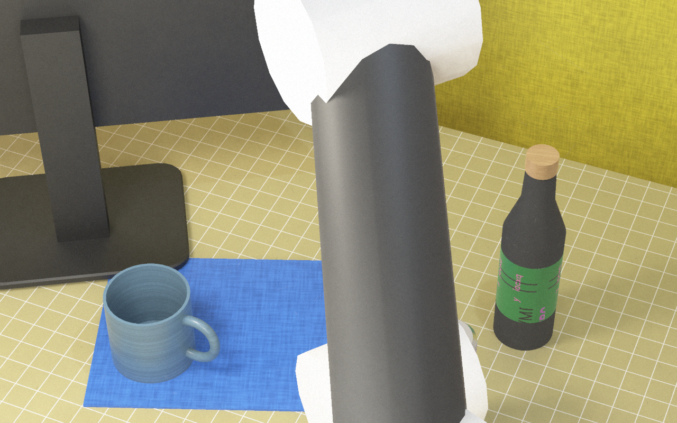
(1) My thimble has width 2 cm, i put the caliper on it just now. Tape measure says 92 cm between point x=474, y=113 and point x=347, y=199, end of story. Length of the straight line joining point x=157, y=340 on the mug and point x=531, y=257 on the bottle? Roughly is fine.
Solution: Around 36 cm
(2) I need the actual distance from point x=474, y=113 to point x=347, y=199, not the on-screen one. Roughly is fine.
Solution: 92 cm
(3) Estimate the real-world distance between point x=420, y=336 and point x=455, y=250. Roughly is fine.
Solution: Around 70 cm
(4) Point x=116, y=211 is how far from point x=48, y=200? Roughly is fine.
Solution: Around 8 cm
